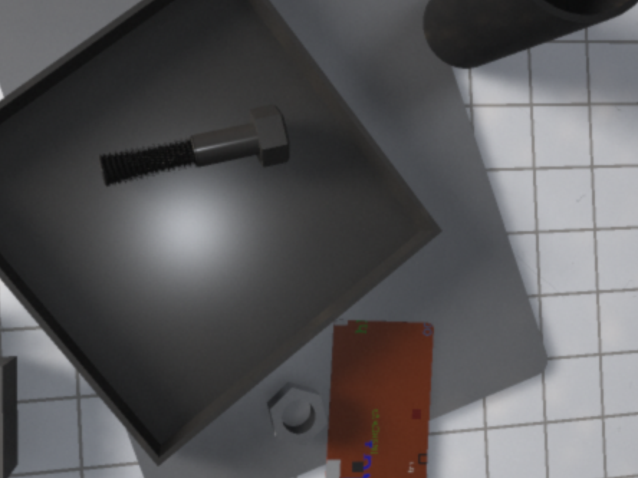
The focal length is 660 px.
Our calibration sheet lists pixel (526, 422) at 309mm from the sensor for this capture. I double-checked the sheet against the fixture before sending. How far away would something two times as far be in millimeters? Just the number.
618

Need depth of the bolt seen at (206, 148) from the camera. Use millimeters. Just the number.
258

